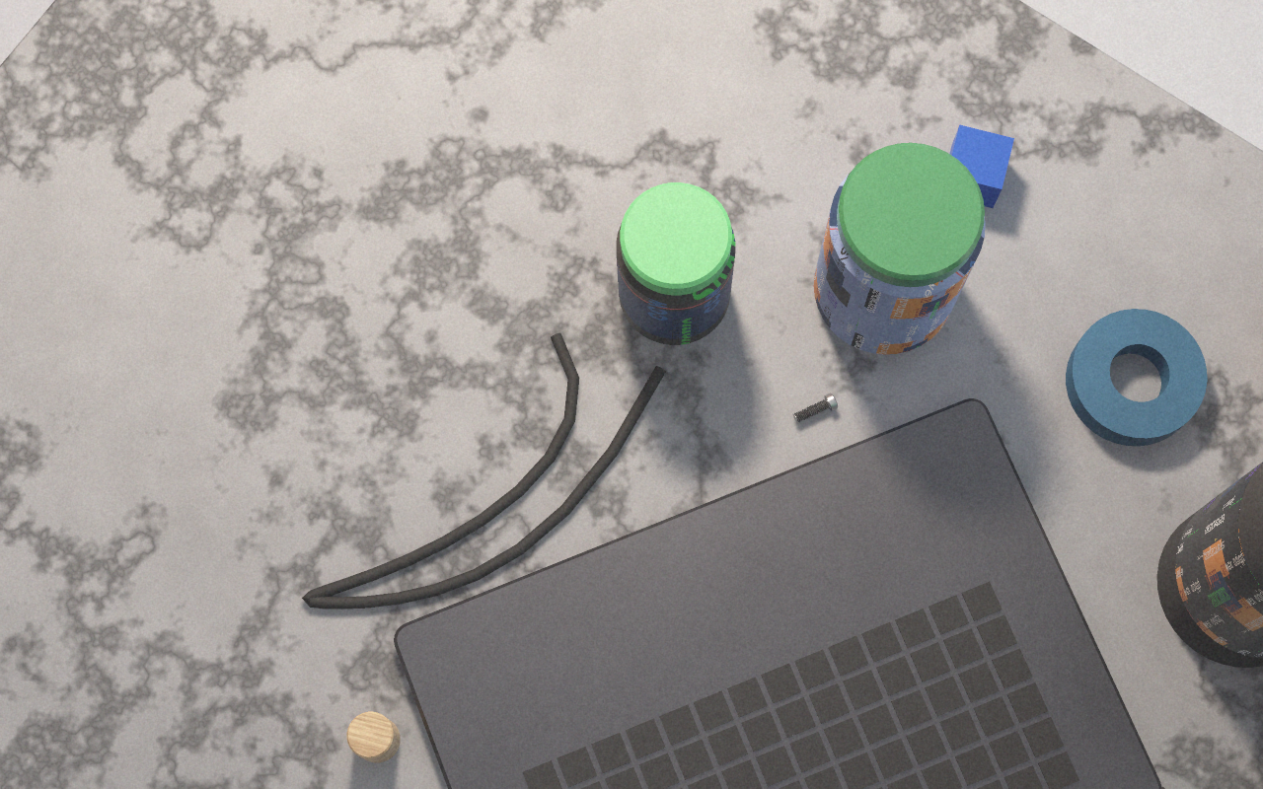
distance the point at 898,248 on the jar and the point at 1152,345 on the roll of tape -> Around 7.4 inches.
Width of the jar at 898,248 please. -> Around 2.9 inches.
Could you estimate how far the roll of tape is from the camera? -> Around 42.7 inches.
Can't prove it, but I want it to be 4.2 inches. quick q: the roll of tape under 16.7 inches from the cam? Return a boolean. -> False
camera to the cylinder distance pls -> Around 40.4 inches.
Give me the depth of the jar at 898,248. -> Around 38.7 inches.
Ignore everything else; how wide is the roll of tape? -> Around 3 inches.
